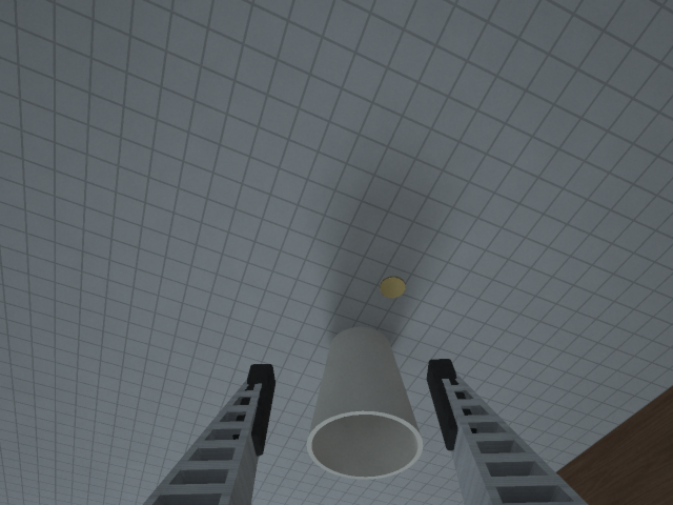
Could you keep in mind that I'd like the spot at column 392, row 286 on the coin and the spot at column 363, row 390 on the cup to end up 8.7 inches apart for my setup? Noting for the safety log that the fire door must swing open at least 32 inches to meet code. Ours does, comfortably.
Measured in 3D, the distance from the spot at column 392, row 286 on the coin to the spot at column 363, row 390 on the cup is 2.9 inches.
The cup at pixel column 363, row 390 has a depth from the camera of 8.3 inches.
